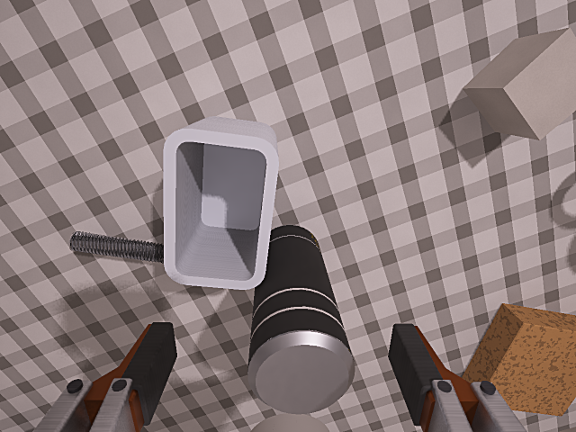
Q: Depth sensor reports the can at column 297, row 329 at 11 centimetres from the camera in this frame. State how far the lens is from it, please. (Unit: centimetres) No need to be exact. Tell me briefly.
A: From what you told me, 11 centimetres.
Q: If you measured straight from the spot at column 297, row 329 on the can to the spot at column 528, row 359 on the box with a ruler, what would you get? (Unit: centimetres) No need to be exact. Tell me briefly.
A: Straight line: 20 centimetres.
